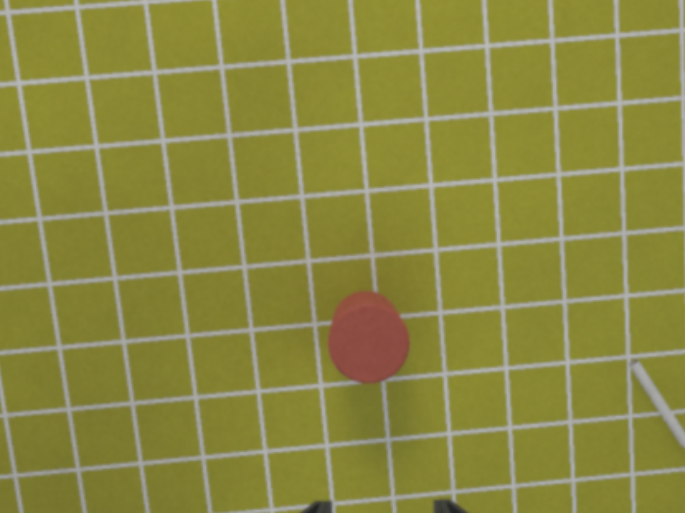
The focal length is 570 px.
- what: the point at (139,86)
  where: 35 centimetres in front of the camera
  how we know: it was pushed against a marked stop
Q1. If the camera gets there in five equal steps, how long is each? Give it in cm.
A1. 7 centimetres

